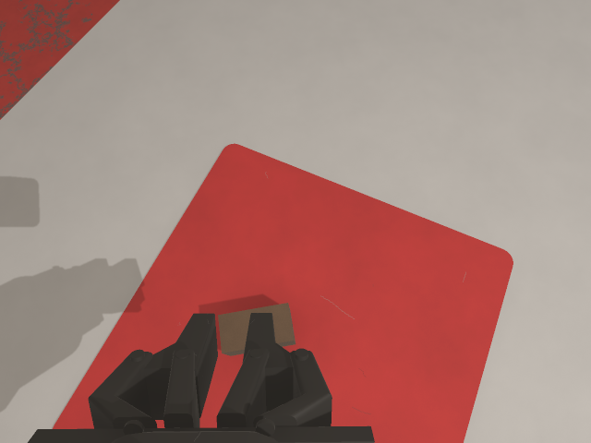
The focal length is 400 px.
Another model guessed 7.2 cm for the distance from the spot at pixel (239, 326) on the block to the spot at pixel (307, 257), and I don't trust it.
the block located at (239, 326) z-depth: 31.7 cm
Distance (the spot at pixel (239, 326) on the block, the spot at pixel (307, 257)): 9.5 cm
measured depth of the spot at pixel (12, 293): 37.5 cm
